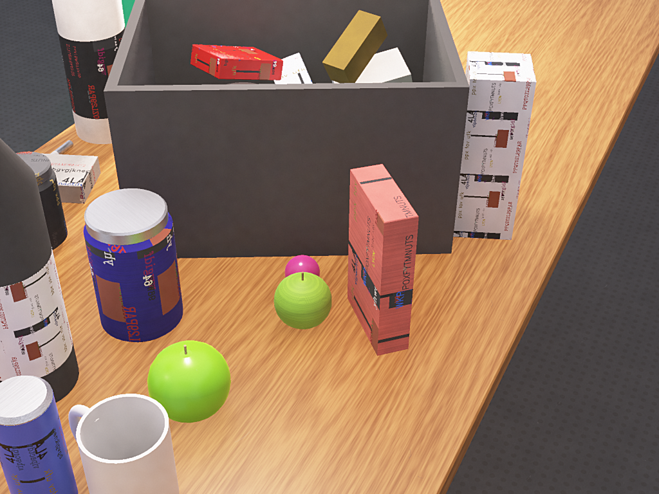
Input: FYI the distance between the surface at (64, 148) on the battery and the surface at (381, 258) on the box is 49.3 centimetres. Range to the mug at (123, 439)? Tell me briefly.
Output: The camera is 67.5 centimetres from the mug at (123, 439).
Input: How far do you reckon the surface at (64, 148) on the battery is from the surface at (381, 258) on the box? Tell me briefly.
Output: It's 49.3 centimetres.
